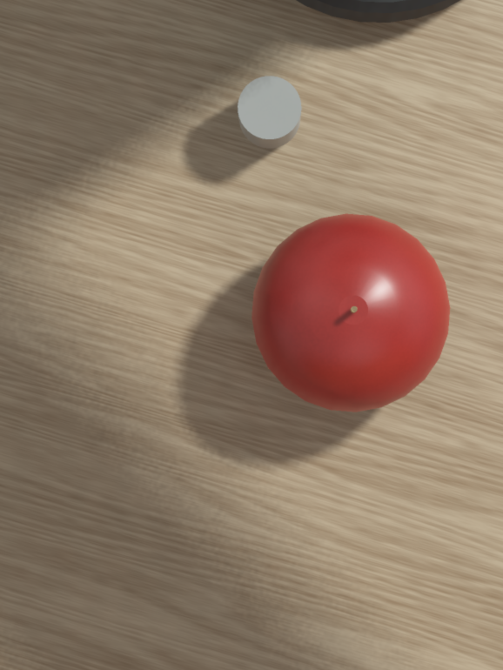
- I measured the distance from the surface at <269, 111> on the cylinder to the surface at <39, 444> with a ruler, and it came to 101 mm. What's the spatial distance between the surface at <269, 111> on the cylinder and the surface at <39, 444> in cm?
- 10.1 centimetres
